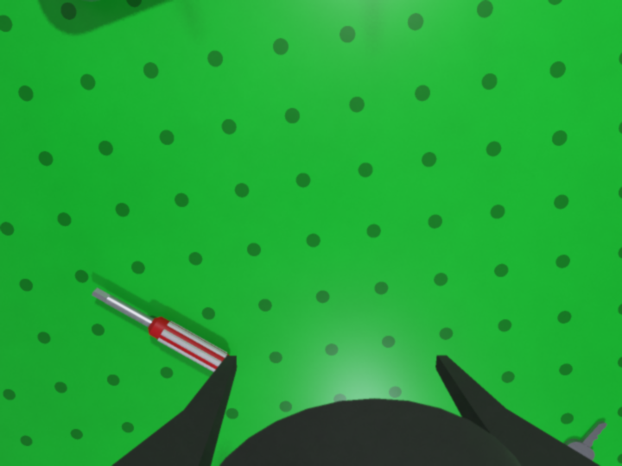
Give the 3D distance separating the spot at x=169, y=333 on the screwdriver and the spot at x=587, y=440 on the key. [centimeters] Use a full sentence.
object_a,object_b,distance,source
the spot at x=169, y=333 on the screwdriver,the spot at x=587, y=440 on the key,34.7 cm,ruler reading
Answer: Between the spot at x=169, y=333 on the screwdriver and the spot at x=587, y=440 on the key, the distance is 34.7cm.
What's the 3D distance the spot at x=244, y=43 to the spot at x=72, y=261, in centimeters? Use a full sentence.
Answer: The segment joining the spot at x=244, y=43 and the spot at x=72, y=261 has a length of 20.7cm.
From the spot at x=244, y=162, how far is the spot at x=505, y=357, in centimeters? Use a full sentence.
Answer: A string stretched from the spot at x=244, y=162 to the spot at x=505, y=357 would measure 25.3cm.
